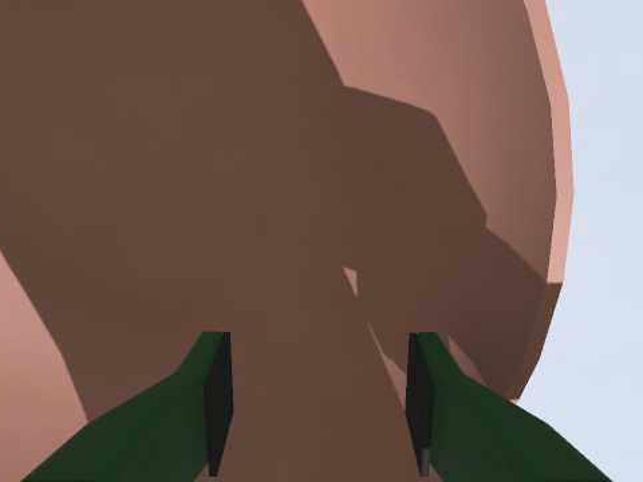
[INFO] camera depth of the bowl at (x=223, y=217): 15 centimeters
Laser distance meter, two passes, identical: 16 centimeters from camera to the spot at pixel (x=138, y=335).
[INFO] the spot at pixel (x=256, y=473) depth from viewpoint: 15 centimeters
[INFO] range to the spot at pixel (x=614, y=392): 17 centimeters
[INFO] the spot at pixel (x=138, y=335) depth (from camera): 16 centimeters
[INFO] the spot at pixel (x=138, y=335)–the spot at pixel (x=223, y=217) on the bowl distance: 4 centimeters
